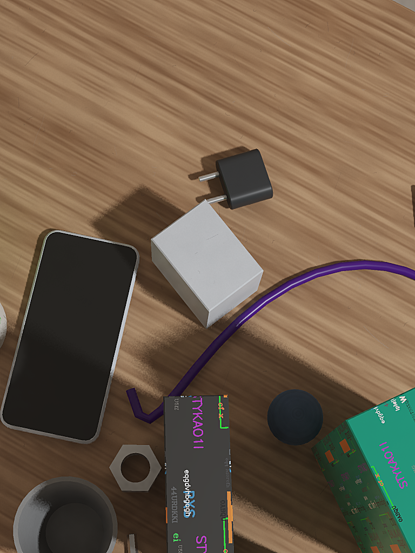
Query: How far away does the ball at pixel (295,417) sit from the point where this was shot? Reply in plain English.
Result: The camera is 0.797 metres from the ball at pixel (295,417).
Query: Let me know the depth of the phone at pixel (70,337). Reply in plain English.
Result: I'd say 0.837 metres.
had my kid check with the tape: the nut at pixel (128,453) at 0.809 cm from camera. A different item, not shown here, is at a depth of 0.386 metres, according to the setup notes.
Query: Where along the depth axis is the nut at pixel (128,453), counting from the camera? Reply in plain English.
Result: That 0.809 cm doesn't fit this picture. I'd estimate 0.809 metres.
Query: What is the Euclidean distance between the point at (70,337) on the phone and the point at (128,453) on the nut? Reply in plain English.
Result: That's roughly 0.096 metres.
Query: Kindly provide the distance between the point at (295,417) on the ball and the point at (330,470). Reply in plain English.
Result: It comes to 0.044 metres.
